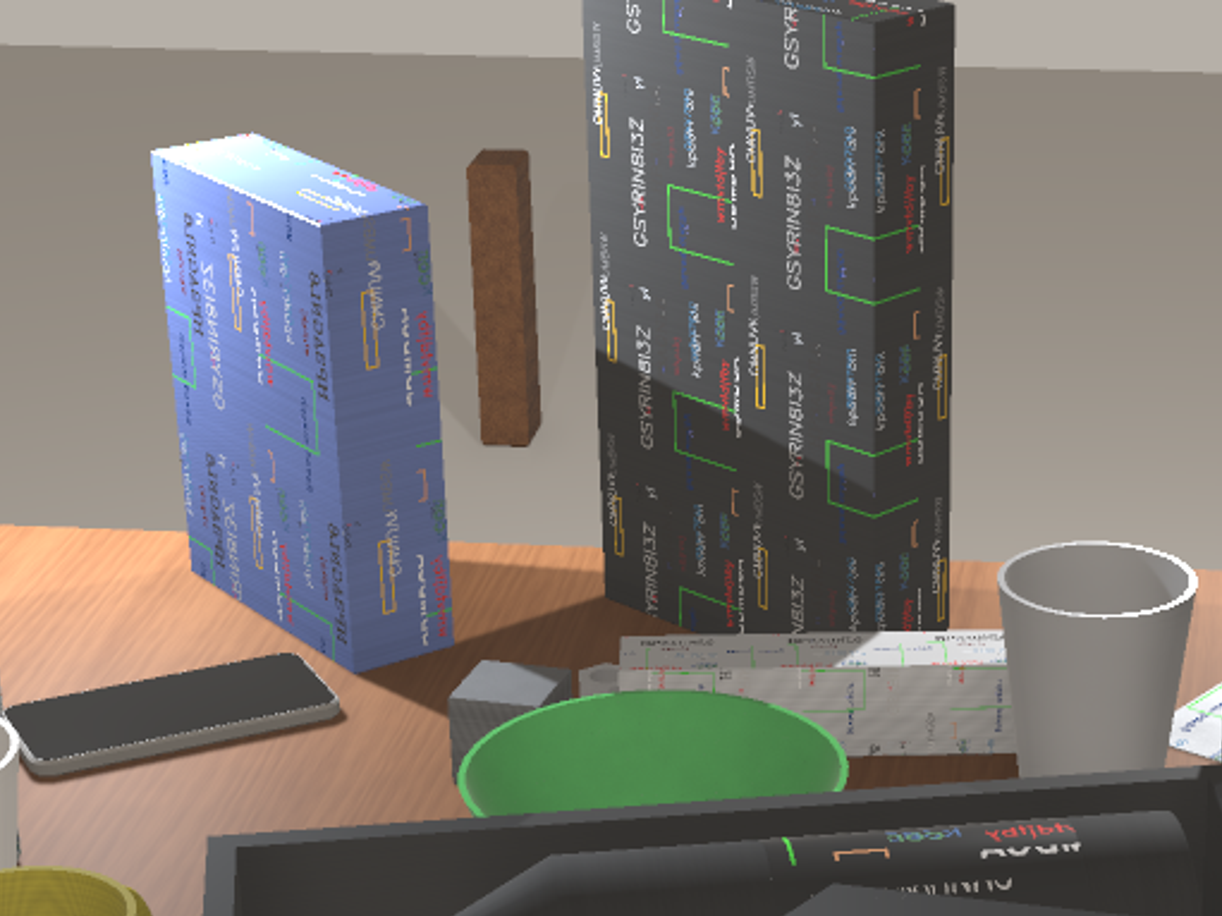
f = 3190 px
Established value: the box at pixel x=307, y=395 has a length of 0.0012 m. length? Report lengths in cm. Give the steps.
0.0012 m can't be right, so I'll go by the picture.
Depth ~ 154.6 cm
Opposite edges: (285, 147), (335, 661)
Apparent span = sqrt((335 - 285)**2 + (661 - 147)**2) = 516 px
Real span = depth * apparent span / focal length = 154.6 * 516 / 3190 = 25.0 cm
